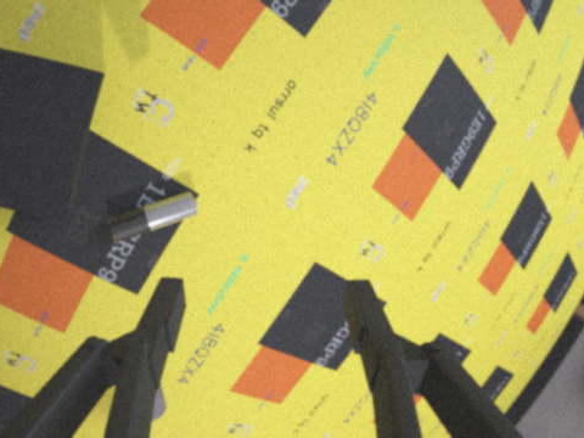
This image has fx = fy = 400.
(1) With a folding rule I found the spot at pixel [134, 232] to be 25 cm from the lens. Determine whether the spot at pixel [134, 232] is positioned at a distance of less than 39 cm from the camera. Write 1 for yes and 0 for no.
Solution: 1
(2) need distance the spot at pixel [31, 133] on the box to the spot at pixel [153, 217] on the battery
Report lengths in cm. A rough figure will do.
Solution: 10 cm
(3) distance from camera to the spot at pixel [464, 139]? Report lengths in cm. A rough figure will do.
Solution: 37 cm
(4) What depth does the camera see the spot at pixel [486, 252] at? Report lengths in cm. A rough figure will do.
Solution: 45 cm
